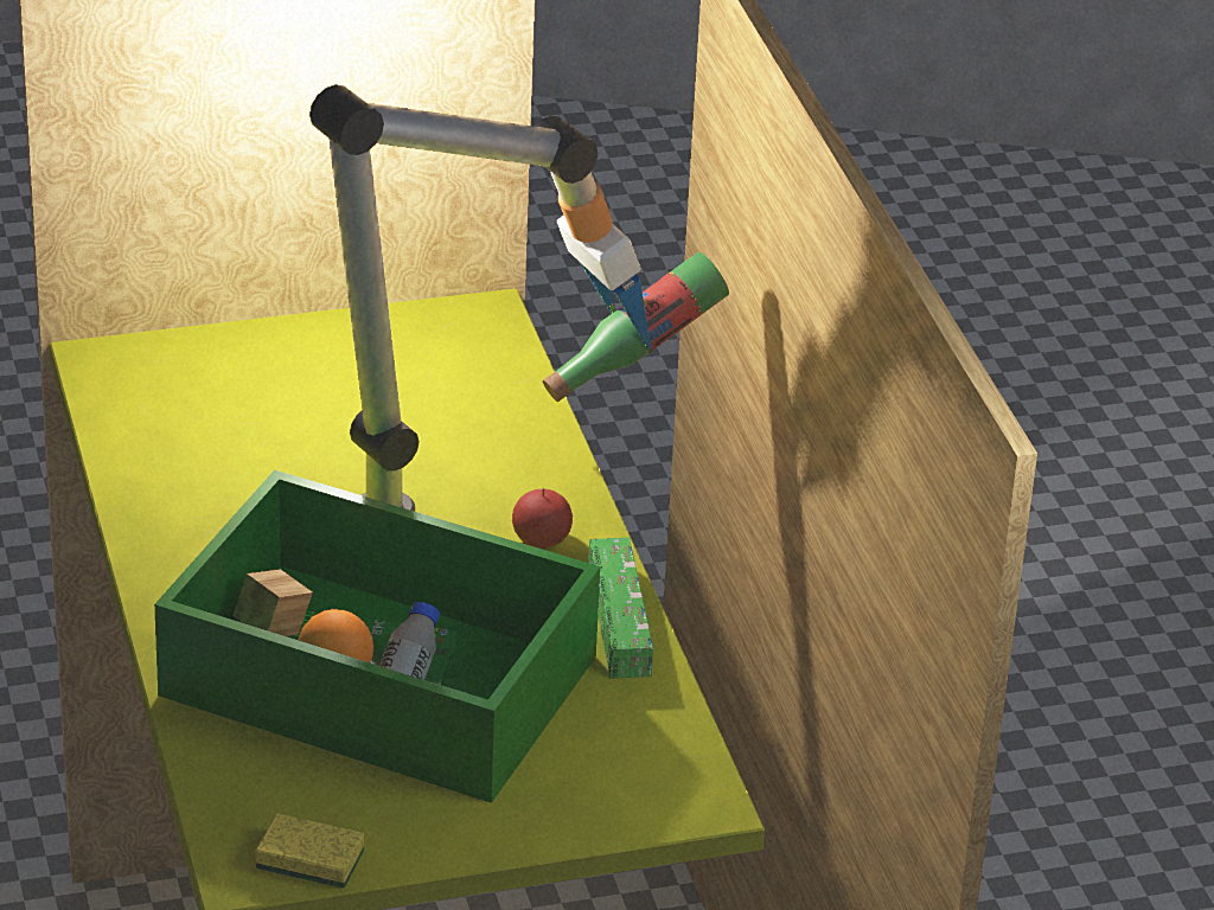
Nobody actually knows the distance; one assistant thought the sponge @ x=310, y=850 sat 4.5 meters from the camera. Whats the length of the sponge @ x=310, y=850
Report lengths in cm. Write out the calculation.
Distance from the camera ~ 361.7 cm
Edges: (262, 839), (357, 861)
Span in pixels = sqrt((357 - 262)**2 + (861 - 839)**2) = 98 px
Focal length ~ 3720 px
True span = distance from the camera * span in pixels / focal length = 361.7 * 98 / 3720 = 9.5 cm
